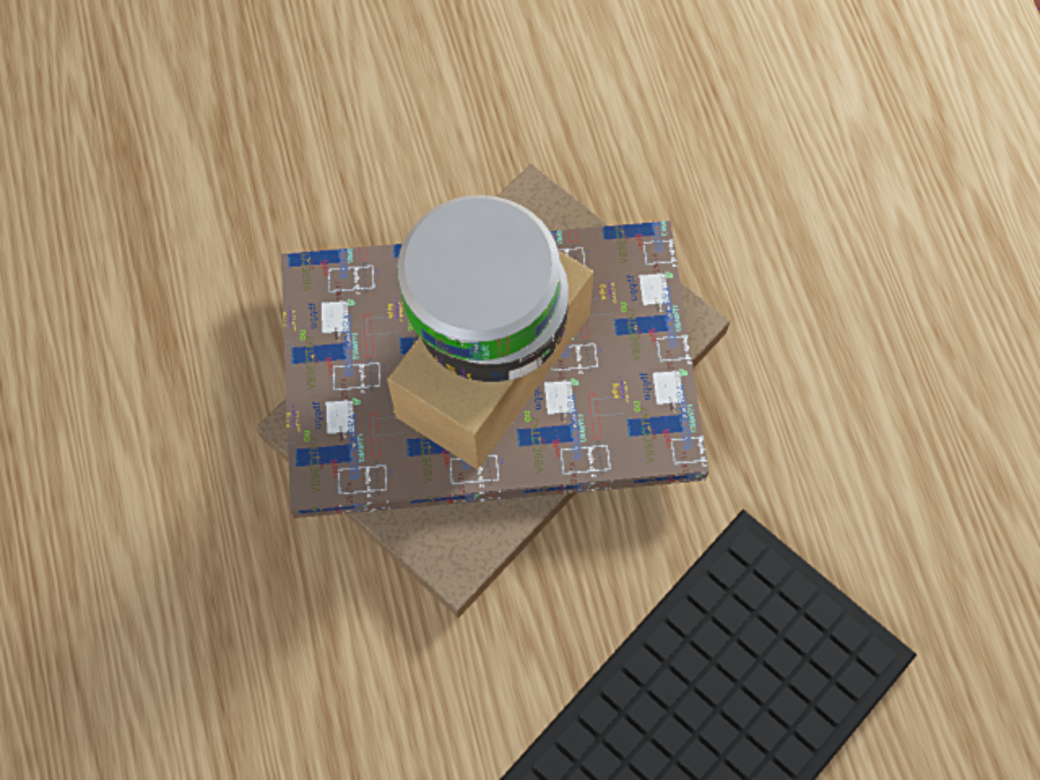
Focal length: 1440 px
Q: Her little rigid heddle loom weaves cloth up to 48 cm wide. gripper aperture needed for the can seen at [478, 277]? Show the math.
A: Distance from the camera: about 74.9 cm
Opposite edges: (398, 277), (558, 277)
Size in pixels = 558 - 398 = 160 px
True size = distance from the camera * size in pixels / focal length = 74.9 * 160 / 1440 = 8.3 cm
